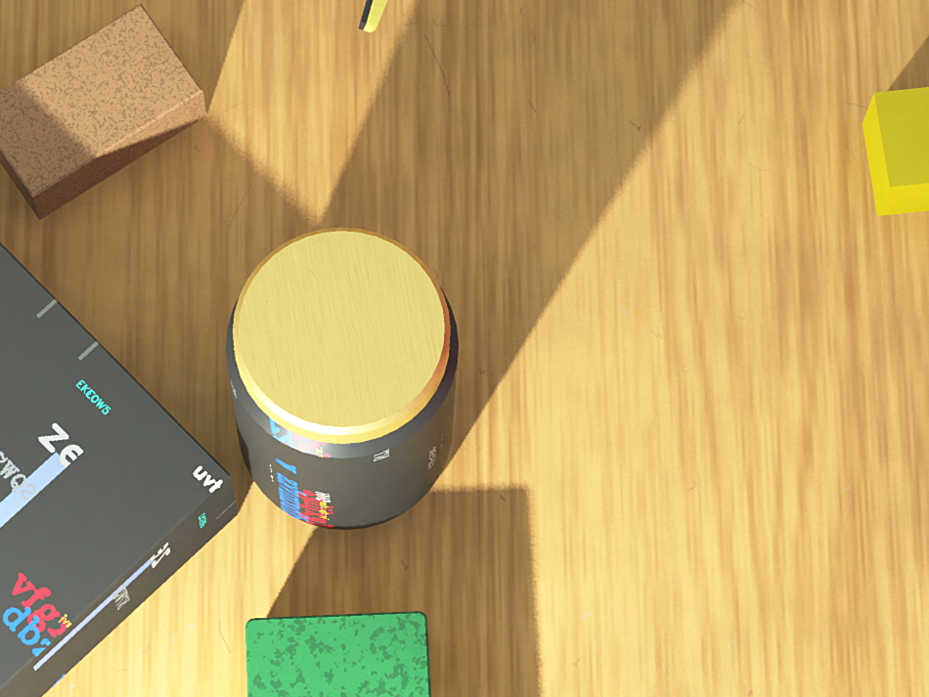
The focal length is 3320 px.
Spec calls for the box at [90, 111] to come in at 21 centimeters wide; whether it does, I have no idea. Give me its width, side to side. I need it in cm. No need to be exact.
5 centimeters

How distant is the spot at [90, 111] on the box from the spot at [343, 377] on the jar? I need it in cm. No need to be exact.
19 centimeters

